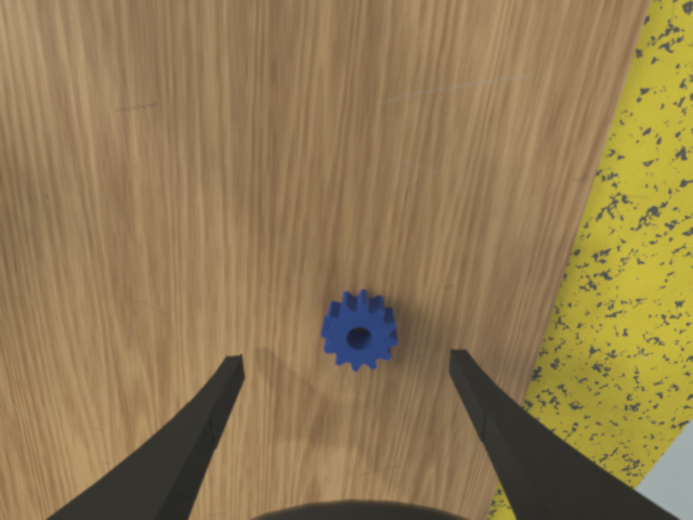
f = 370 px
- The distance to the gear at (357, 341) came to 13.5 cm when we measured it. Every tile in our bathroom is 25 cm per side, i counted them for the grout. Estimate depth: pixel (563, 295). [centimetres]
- 13.6 cm
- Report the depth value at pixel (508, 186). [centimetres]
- 12.2 cm
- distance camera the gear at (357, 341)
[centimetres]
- 13.5 cm
